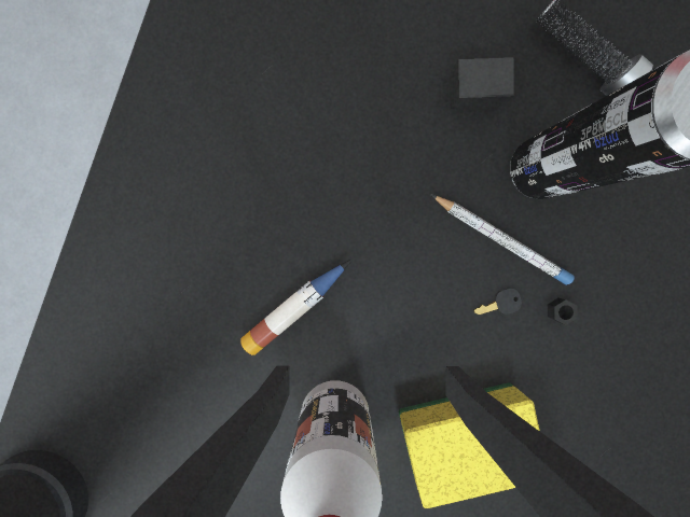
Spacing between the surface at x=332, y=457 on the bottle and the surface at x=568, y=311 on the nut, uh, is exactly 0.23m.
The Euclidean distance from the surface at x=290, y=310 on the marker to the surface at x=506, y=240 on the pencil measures 0.188m.
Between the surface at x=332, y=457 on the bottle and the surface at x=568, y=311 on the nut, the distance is 0.23m.
